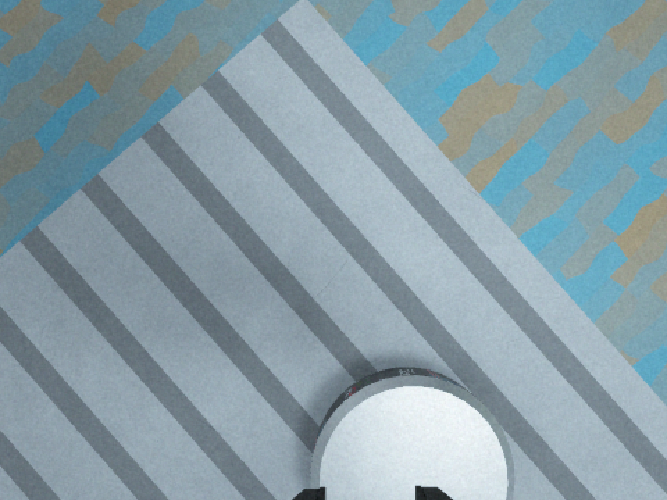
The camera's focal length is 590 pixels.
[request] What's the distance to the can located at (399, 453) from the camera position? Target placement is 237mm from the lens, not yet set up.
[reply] Approximately 236mm.
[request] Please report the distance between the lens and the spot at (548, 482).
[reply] Approximately 267mm.
